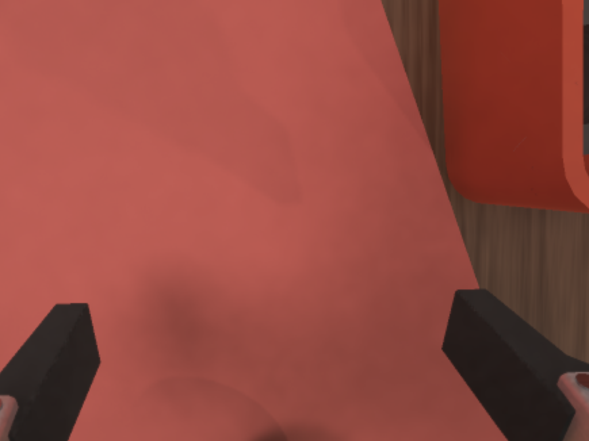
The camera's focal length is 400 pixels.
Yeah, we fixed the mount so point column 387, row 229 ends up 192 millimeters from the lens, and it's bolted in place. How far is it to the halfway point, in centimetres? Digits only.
9.6
